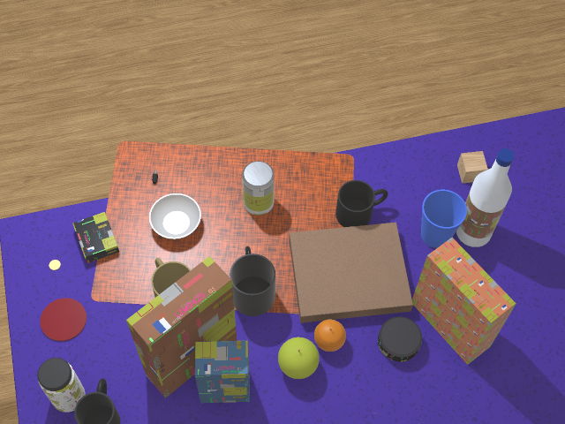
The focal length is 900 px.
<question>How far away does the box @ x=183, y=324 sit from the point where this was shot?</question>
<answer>Looks like 154cm.</answer>
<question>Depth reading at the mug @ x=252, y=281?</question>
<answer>That's 187cm.</answer>
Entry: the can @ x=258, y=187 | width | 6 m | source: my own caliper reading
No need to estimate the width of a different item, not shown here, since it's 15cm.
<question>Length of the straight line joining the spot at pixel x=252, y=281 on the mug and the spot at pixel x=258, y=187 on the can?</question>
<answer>The distance is about 19cm.</answer>
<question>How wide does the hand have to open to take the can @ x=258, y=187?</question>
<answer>I think there's been a mix-up: it looks like 6cm, not 6 m.</answer>
